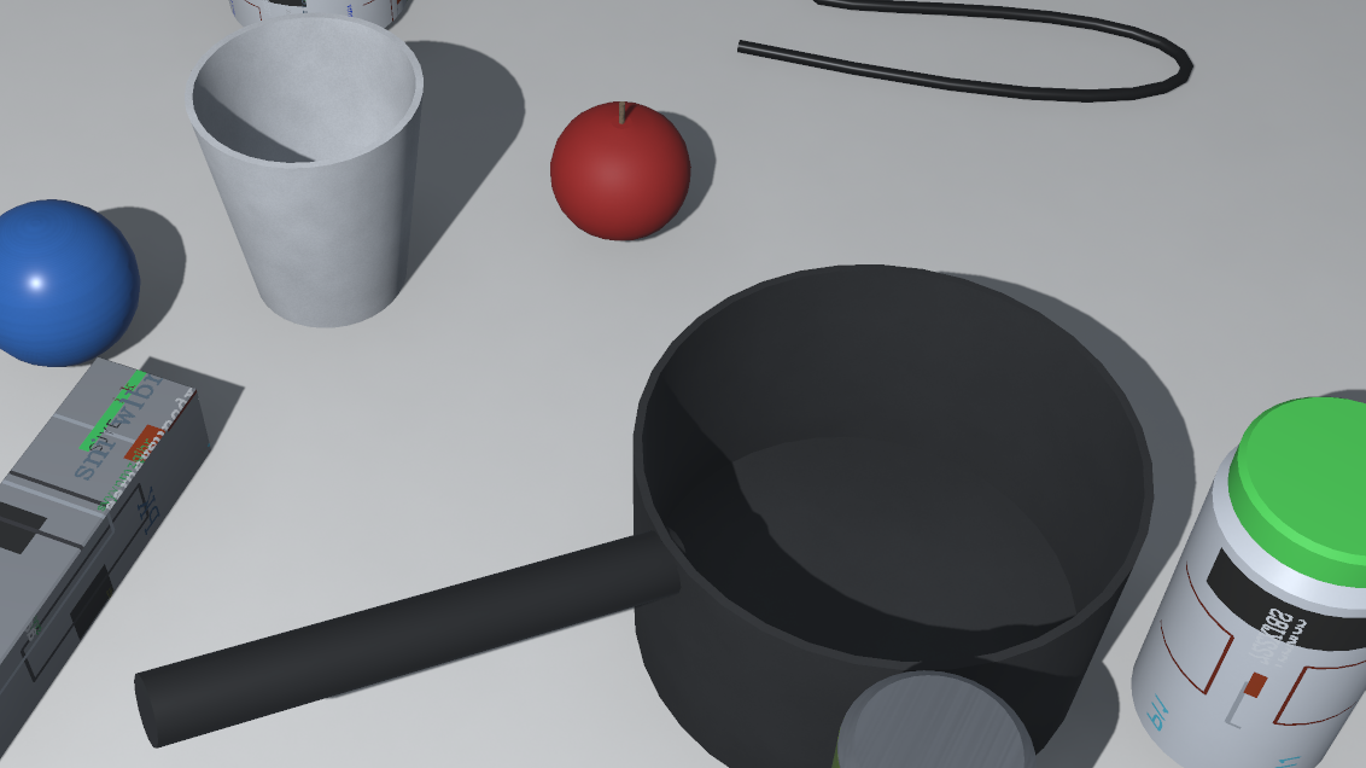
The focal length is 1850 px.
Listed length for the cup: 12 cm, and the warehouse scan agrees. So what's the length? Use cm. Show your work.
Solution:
Actual size ≈ 12.0 cm, as given
There's nothing to calculate: the length is 12.0 cm.
